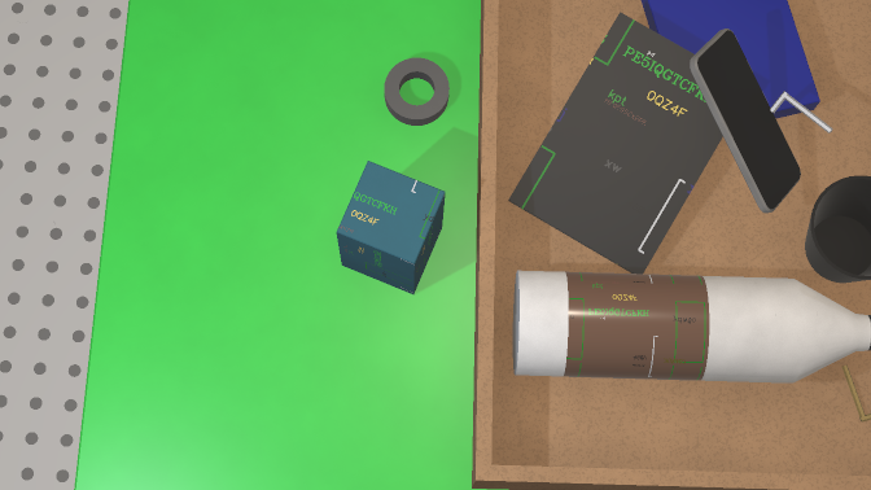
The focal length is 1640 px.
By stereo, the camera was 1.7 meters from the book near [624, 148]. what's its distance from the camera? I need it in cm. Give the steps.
Depth = 170.0 cm (as stated)
There's nothing to calculate: the depth is 170.0 cm.
